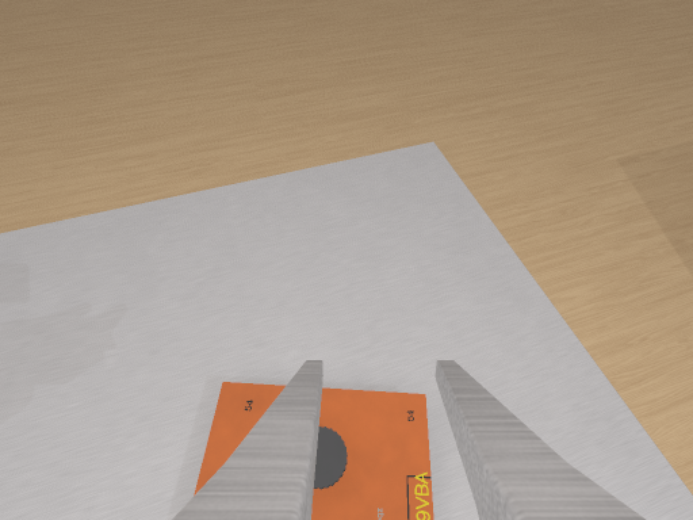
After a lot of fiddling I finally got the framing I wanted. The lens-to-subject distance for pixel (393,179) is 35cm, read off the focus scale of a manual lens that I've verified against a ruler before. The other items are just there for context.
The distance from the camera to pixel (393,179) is 35cm.
